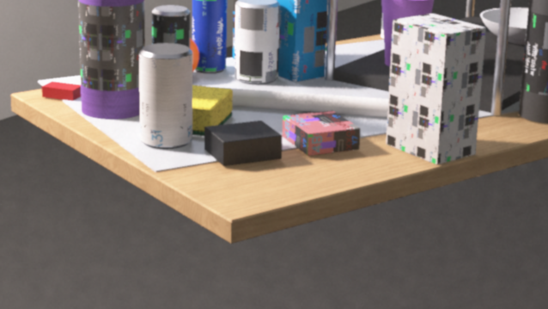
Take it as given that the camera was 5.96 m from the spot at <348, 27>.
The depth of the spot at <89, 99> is 1.55 m.
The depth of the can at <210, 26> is 1.75 m.
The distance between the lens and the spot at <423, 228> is 3.49 m.
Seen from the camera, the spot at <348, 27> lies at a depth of 5.96 m.
